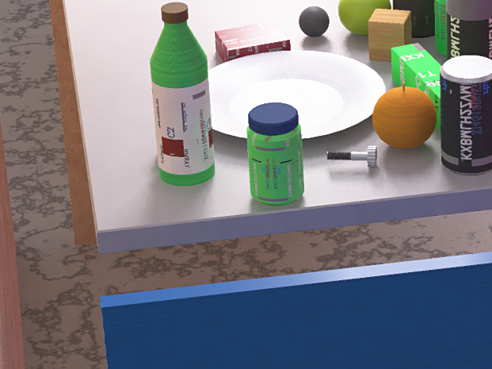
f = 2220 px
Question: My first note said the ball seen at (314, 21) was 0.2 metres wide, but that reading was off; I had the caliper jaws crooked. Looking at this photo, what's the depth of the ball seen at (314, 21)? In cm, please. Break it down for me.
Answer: Real size ≈ 3.8 cm
Opposite edges: (299, 21), (329, 21)
Size in pixels = 329 - 299 = 30 px
Depth = focal length * real size / size in pixels = 2220 * 3.8 / 30 = 281.2 cm
